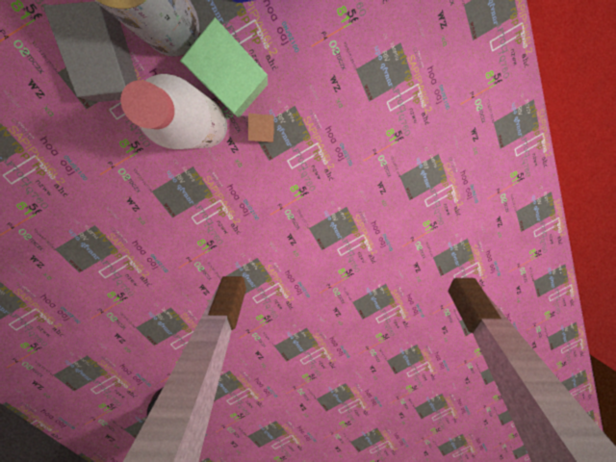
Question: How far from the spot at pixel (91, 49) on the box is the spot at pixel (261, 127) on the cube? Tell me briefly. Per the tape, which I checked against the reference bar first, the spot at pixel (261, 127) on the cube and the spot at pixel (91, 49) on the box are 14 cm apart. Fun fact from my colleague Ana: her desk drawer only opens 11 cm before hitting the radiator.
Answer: It's 14 cm, as stated.

